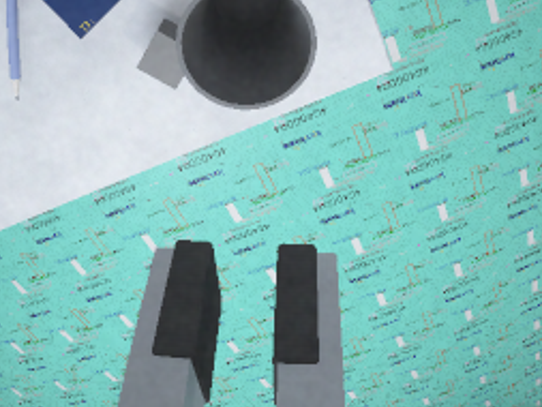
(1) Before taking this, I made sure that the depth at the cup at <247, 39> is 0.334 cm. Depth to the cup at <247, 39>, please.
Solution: 0.334 cm can't be right. It looks like about 0.334m.
